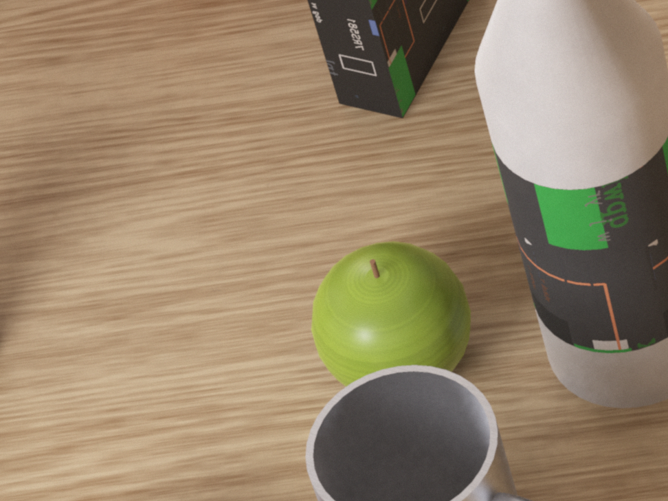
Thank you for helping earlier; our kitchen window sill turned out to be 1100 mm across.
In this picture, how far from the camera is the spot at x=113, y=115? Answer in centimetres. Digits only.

169

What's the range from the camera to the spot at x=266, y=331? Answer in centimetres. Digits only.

159

